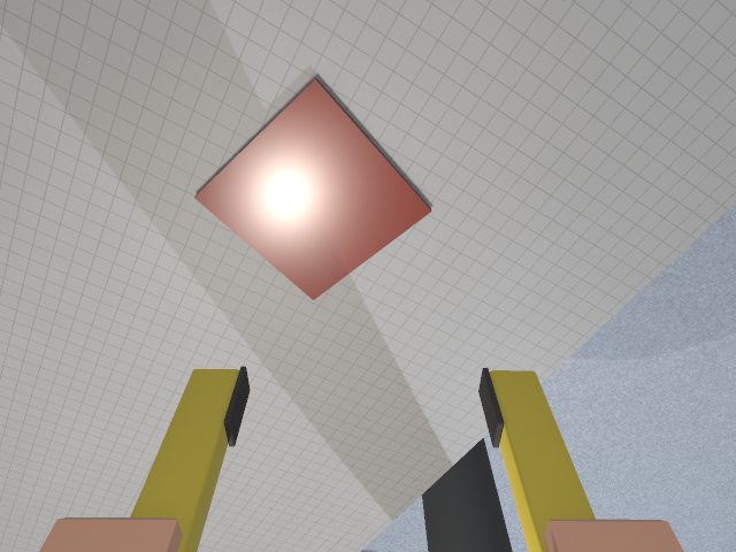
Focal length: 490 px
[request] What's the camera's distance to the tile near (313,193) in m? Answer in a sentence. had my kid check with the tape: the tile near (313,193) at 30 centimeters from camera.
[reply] The camera is 0.3 m from the tile near (313,193).
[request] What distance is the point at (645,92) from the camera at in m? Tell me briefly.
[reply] 0.274 m from the camera.
